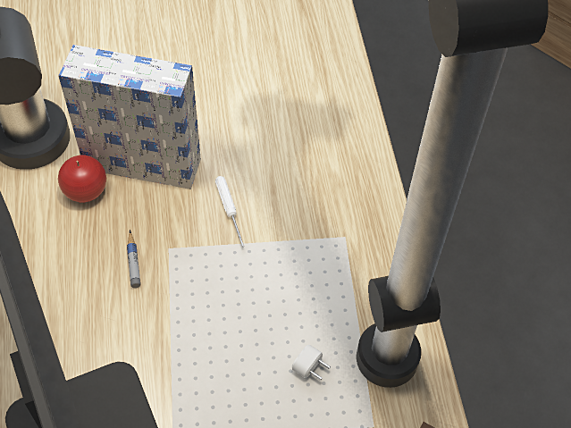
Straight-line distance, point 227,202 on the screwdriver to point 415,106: 128.1 centimetres.
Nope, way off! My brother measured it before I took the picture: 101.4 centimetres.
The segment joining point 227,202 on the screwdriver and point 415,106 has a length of 101.4 centimetres.
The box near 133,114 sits 94.4 centimetres from the camera.
